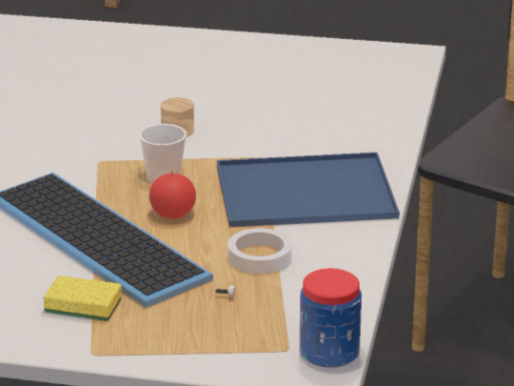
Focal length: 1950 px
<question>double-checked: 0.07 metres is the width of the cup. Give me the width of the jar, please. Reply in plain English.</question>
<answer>The span of the jar from edge to edge is 0.08 metres.</answer>
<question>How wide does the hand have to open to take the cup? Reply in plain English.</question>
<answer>Edge to edge, the cup spans 0.07 metres.</answer>
